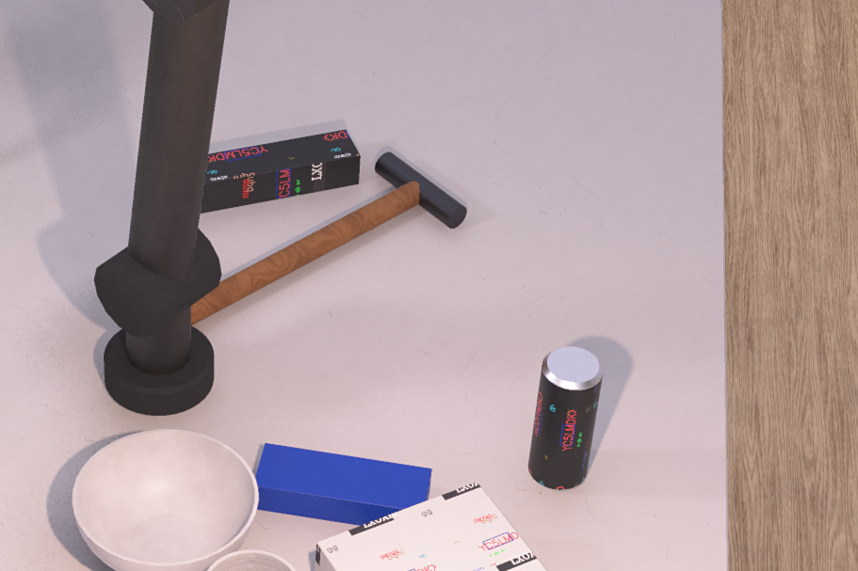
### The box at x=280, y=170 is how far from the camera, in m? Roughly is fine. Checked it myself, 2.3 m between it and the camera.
2.3 m

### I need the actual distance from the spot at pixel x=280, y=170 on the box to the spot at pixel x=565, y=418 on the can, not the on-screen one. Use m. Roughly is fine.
0.5 m

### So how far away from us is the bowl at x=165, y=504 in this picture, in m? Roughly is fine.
2 m

